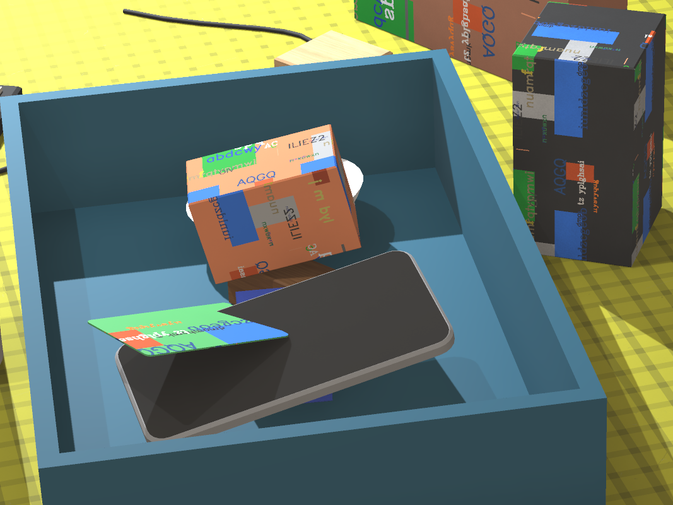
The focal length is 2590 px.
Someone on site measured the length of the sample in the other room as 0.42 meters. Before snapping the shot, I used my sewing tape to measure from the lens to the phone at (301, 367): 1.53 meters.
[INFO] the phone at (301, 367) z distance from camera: 1.53 meters
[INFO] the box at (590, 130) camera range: 1.69 meters
